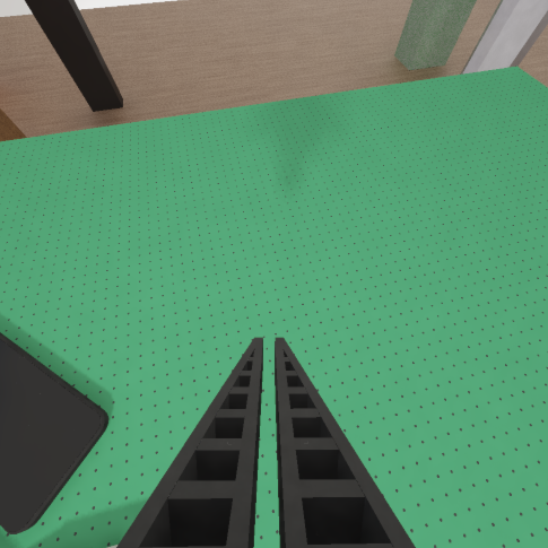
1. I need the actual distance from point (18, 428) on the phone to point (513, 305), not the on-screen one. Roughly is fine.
42cm
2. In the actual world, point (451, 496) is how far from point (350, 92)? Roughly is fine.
They're about 51cm apart.
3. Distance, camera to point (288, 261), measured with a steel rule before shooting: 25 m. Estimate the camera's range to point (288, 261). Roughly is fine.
Roughly 25cm. The 25 m figure must have the wrong number or unit.
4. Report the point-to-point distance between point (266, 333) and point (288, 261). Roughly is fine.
~8cm
